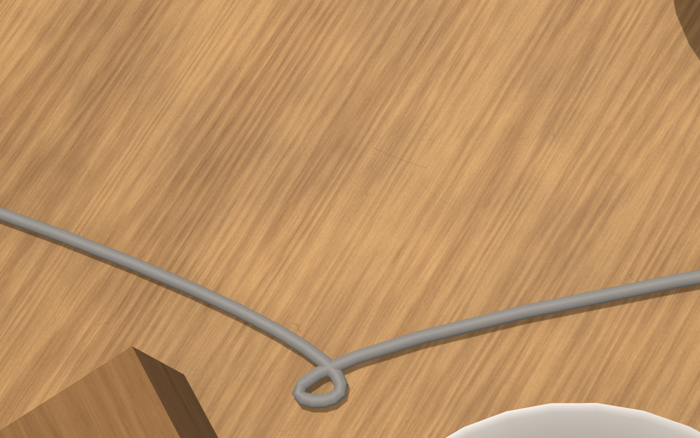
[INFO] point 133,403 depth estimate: 14.4 inches.
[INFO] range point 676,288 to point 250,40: 7.3 inches.
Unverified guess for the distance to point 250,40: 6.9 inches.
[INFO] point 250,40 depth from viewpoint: 17.9 inches.
